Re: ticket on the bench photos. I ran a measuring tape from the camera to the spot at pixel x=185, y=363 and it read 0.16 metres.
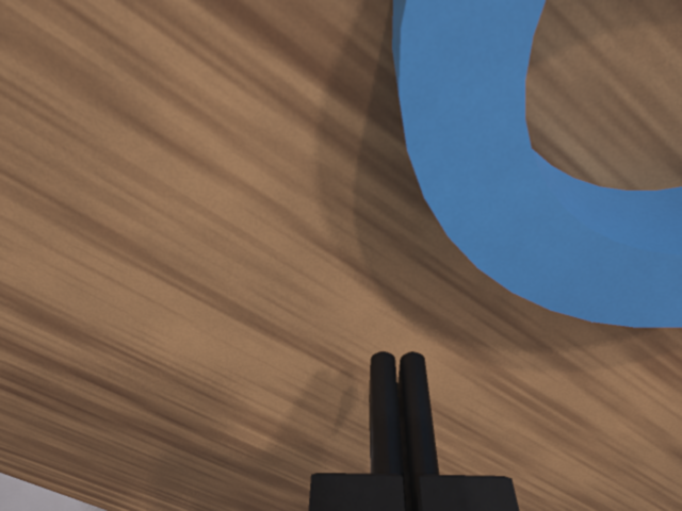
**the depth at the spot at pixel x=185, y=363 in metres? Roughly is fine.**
0.16 metres

